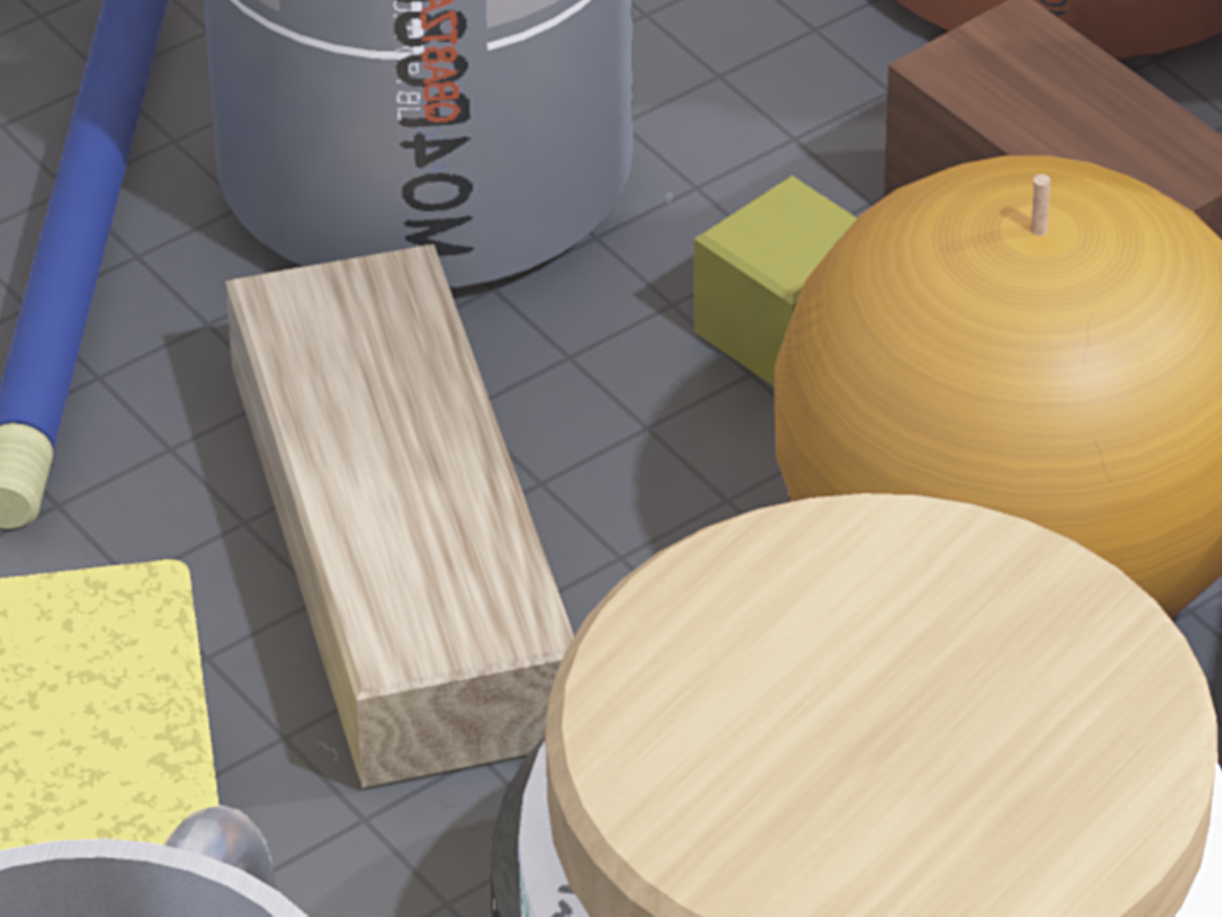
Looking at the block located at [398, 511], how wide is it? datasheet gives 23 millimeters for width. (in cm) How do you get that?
True span ≈ 2.3 cm (from the question)
So the width is 2.3 cm.
